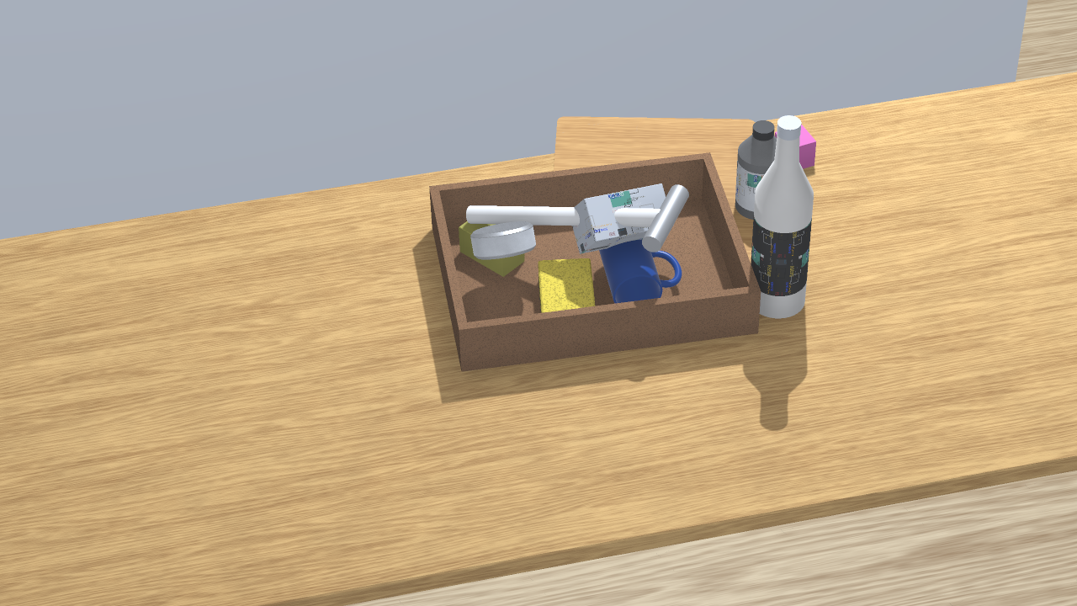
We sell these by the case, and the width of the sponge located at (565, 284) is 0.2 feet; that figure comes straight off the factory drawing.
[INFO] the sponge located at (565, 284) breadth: 0.2 feet
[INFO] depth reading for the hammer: 8.3 feet
